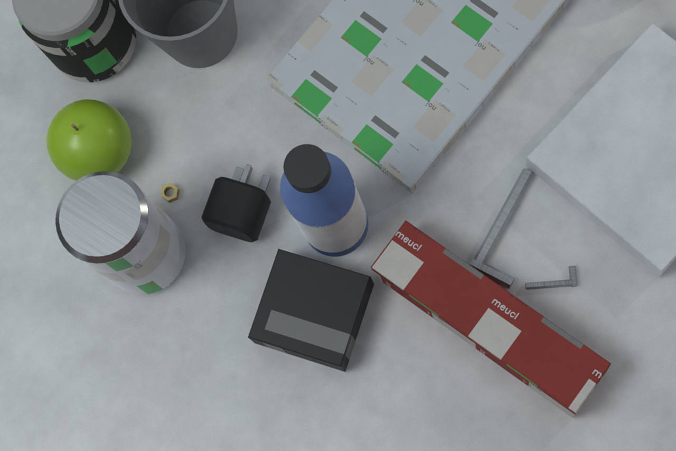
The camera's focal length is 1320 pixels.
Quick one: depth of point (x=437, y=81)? 101.4 centimetres.
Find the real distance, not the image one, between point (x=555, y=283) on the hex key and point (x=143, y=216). 30.8 centimetres.
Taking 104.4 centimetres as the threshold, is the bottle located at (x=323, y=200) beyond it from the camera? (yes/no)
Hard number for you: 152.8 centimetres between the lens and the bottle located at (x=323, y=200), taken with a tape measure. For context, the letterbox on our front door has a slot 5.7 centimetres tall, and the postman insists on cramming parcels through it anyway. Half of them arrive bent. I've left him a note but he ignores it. Yes.
